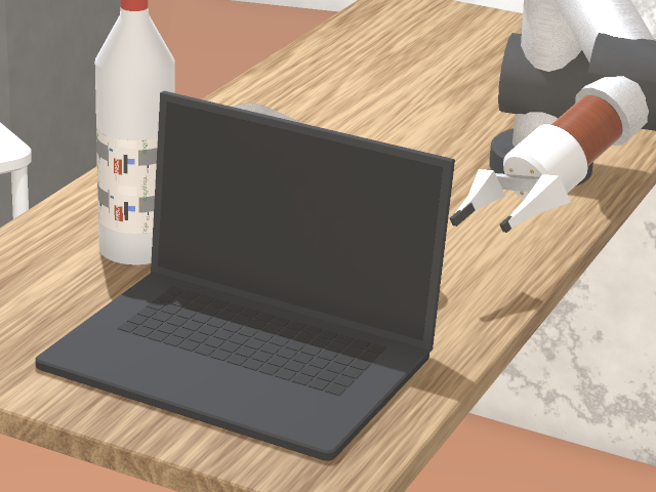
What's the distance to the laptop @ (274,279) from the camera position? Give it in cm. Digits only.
192

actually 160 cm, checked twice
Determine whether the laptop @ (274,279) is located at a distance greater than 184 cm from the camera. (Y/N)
N

